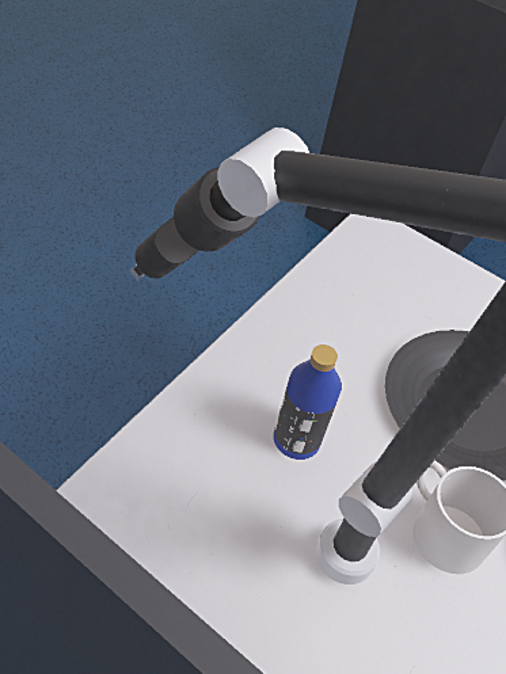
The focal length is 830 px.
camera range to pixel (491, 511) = 1.059 metres
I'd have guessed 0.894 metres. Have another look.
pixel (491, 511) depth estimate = 1.059 metres
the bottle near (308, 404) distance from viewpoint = 1.018 metres
